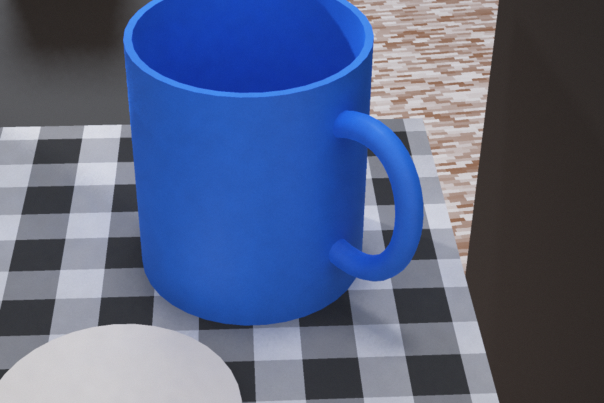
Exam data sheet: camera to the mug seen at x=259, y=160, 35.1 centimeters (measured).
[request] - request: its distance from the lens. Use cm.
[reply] 35.1 centimeters
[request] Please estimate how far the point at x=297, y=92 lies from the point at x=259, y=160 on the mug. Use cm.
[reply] ~2.5 centimeters
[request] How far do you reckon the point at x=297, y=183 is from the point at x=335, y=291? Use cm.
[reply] ~5.4 centimeters
